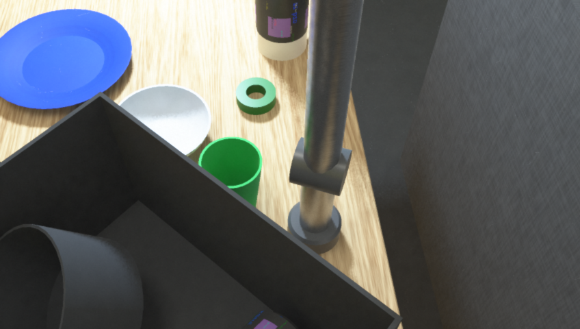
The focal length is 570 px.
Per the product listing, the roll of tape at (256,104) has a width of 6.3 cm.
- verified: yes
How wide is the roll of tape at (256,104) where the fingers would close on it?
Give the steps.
True size ≈ 6.3 cm, as given
So the width is 6.3 cm.
